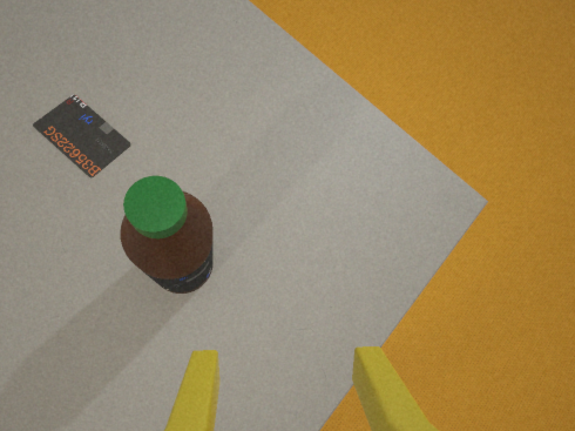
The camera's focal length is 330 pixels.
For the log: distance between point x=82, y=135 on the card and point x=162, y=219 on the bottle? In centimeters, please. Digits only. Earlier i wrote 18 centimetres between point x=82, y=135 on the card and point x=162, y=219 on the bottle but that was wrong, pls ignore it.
24
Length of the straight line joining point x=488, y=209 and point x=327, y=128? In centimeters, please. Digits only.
139
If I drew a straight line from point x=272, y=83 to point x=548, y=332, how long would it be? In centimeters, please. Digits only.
155
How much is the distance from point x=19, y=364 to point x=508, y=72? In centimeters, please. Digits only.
221
